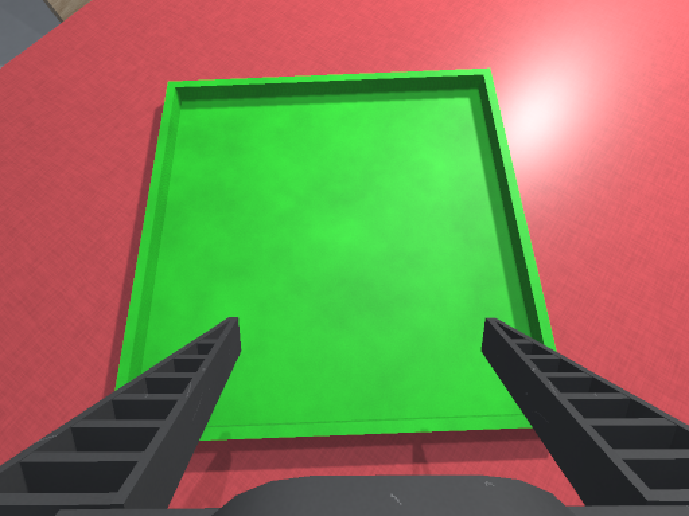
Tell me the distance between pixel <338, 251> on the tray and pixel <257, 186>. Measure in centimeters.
Approximately 9.4 cm.
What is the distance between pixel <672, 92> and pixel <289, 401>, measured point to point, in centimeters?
Approximately 44.9 cm.
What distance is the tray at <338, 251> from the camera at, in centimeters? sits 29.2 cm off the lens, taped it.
29.2 cm.
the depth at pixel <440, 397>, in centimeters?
Approximately 25.3 cm.
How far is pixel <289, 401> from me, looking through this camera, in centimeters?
Approximately 25.4 cm.
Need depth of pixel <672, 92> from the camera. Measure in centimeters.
Approximately 34.7 cm.
